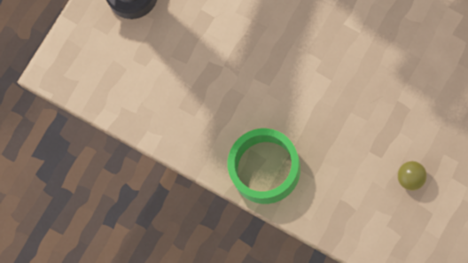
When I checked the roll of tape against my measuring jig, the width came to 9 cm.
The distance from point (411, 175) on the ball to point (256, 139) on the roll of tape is 21 cm.
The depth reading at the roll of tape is 188 cm.
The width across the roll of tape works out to 9 cm.
